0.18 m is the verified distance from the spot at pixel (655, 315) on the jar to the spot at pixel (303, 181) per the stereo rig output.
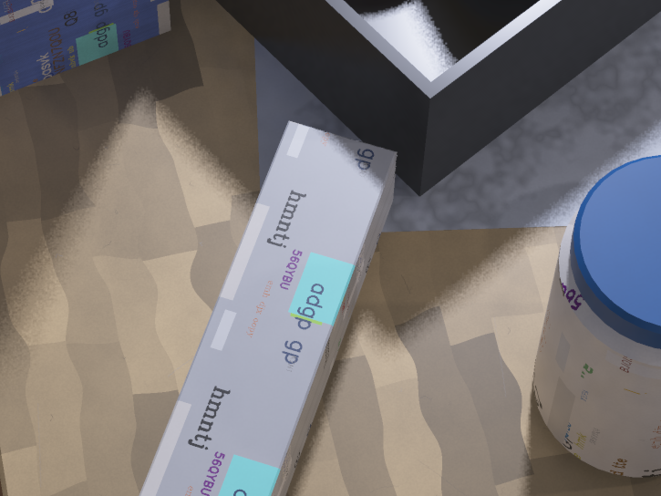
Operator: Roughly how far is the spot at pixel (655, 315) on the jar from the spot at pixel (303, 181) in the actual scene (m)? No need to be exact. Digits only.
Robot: 0.18
